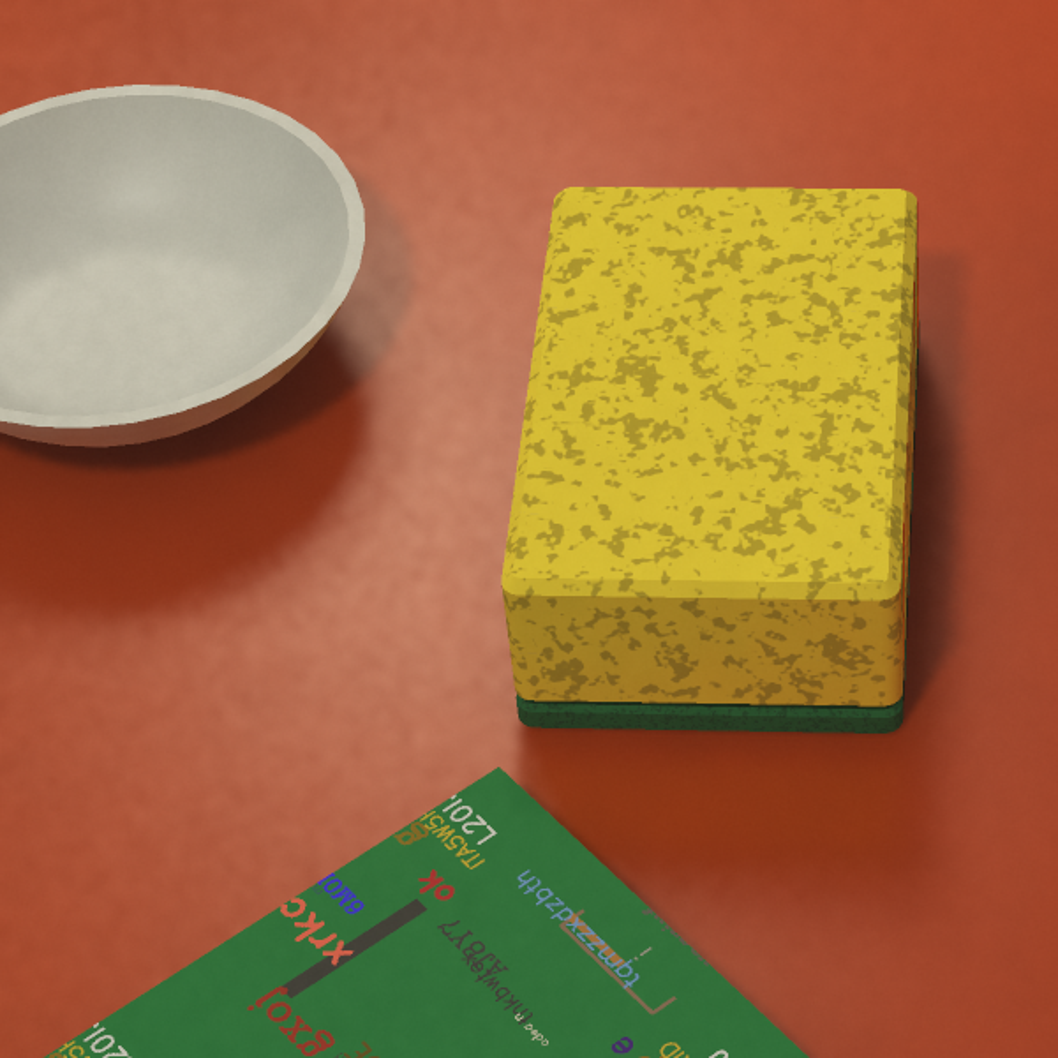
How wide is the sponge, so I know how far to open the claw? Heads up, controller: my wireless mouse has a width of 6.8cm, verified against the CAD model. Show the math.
Depth ≈ 67.9 cm
Opposite edges: (520, 454), (913, 462)
Apparent size = √((913 − 520)² + (462 − 454)²) = 393 px
Focal length ≈ 4020 px
True size = depth × apparent size / focal length = 67.9 × 393 / 4020 = 6.6 cm
